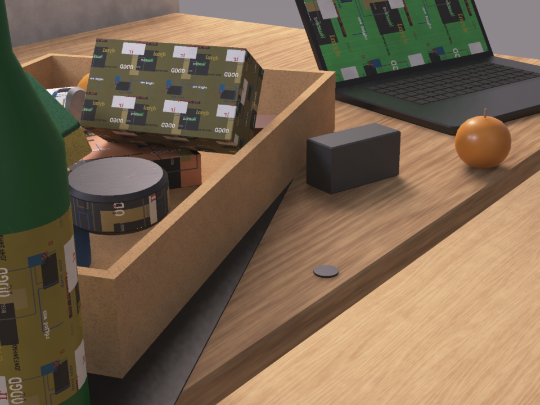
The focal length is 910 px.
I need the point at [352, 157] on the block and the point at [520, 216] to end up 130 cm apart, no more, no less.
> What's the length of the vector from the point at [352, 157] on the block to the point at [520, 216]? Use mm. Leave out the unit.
2491
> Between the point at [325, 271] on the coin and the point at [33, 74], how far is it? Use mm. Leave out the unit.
591
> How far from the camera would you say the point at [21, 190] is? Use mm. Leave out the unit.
466
